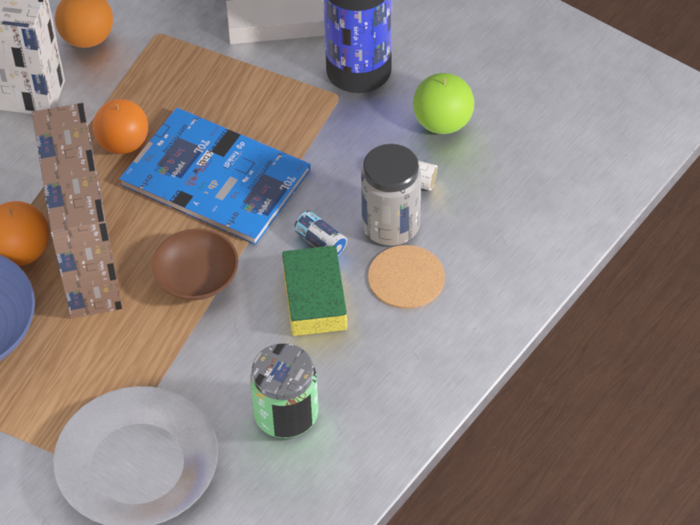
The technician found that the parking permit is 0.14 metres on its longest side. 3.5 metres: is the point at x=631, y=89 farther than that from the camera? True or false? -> false
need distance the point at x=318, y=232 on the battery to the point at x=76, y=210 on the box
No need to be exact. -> 0.3 metres
